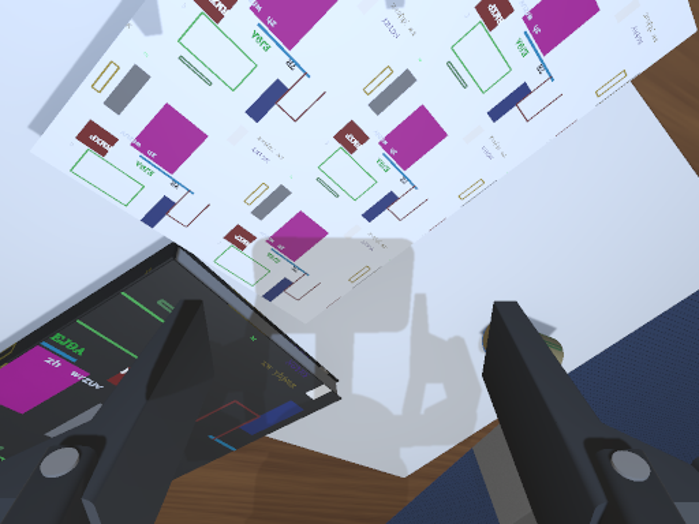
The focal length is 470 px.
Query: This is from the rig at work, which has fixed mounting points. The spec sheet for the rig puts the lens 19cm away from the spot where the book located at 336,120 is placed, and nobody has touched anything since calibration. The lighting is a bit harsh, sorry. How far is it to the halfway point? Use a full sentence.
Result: It works out to 9.5cm.
